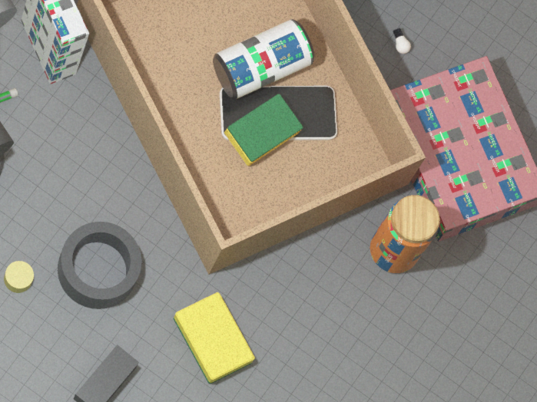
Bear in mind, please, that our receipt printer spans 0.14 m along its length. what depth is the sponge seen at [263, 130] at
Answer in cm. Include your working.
Actual span ≈ 9.2 cm
Edges: (235, 148), (291, 111)
Span in pixels = √((291 - 235)² + (148 - 111)²) = 67 px
Focal length ≈ 3660 px
Distance = focal length × actual span / span in pixels = 3660 × 9.2 / 67 = 502.6 cm
